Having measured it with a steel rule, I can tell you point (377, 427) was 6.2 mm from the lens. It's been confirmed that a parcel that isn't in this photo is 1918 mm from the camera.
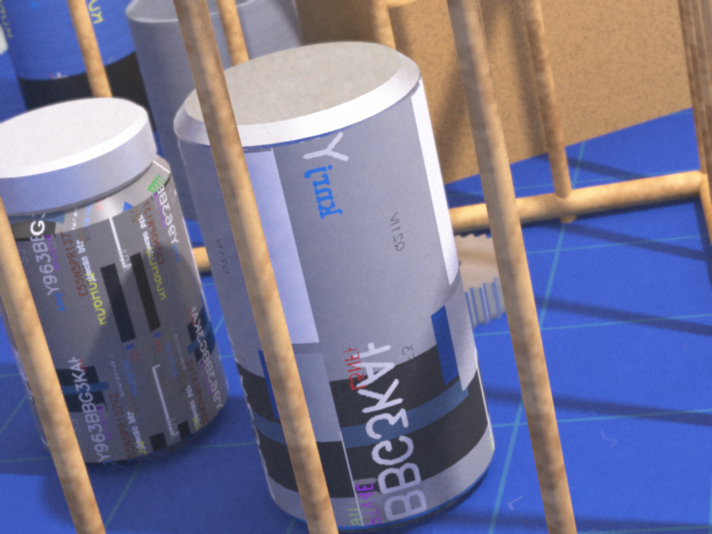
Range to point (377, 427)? Roughly 480 mm. The 6.2 mm figure must have the wrong number or unit.
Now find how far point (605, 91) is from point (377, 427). I'd say 280 mm.
